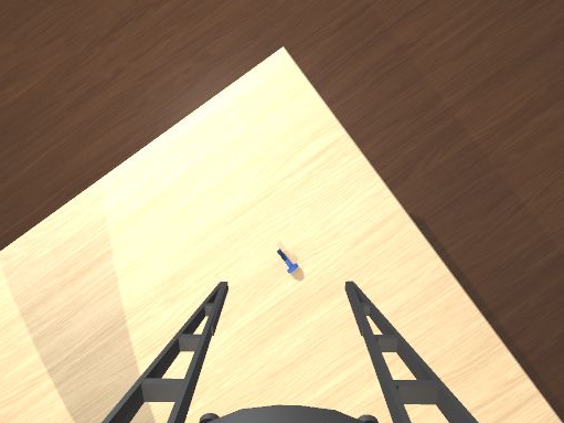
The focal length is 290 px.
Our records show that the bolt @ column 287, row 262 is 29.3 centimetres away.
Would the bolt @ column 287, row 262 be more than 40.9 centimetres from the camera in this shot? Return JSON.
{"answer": false}
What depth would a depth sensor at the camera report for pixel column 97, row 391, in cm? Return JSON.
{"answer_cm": 31}
